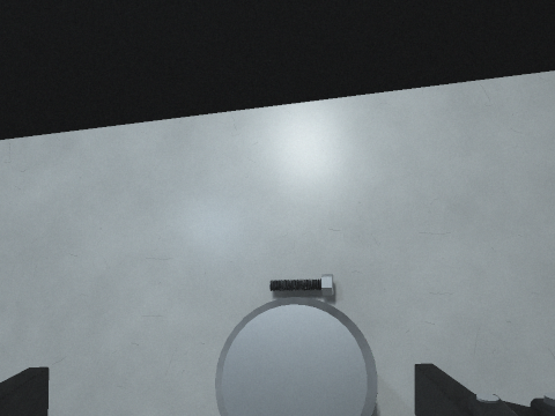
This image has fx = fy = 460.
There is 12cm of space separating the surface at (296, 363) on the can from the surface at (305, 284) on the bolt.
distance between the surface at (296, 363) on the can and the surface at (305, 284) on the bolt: 12cm
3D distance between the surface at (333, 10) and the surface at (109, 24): 30.6cm
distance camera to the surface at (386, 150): 33cm
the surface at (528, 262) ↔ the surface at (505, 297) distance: 2.7cm
